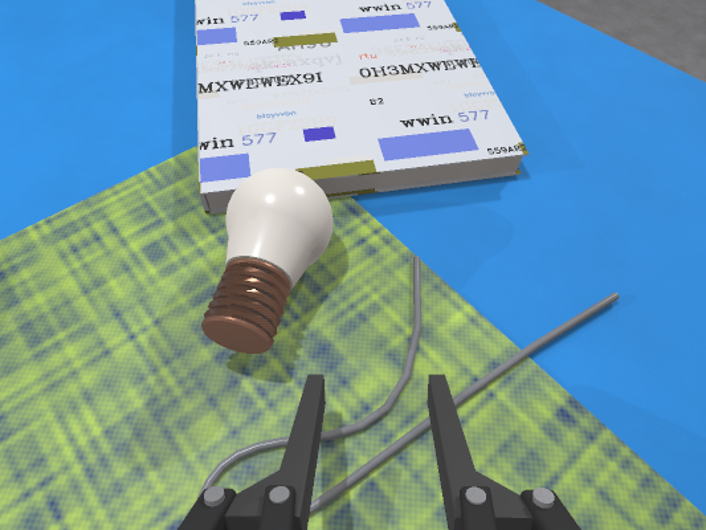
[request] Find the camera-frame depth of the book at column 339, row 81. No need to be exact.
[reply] 27 centimetres
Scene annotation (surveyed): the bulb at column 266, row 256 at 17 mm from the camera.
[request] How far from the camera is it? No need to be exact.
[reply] It looks closer to 17 centimetres, so I'd double-check that 17 mm.
